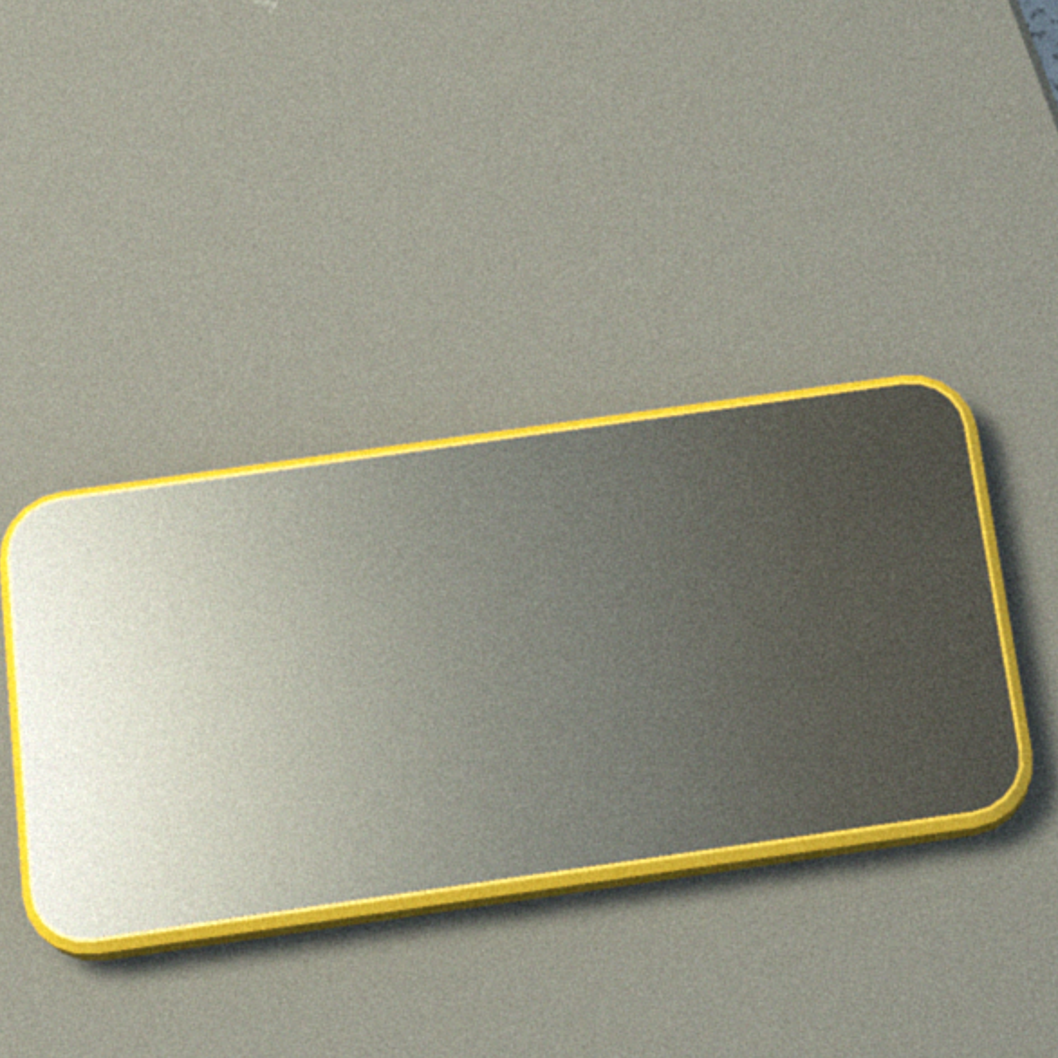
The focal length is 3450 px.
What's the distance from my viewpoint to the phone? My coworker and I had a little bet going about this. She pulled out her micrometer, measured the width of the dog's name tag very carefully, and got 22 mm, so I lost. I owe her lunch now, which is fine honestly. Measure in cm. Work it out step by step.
Actual size: about 7.4 cm
Endpoints: (471, 436), (537, 897)
Size in the image = sqrt((537 - 471)^2 + (897 - 436)^2) = 466 px
Distance = focal length * actual size / size in the image = 3450 * 7.4 / 466 = 54.8 cm
